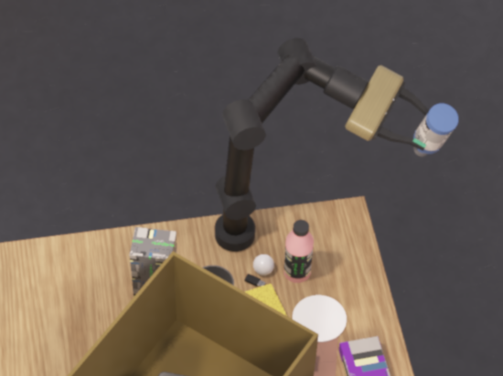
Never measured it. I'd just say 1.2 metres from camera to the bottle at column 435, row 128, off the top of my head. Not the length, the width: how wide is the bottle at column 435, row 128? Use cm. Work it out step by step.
Distance from the camera ≈ 251.7 cm
Edges: (421, 122), (446, 139)
Size in pixels = sqrt((446 - 421)^2 + (139 - 122)^2) = 30 px
Focal length ≈ 1350 px
Real size = distance from the camera * size in pixels / focal length = 251.7 * 30 / 1350 = 5.6 cm
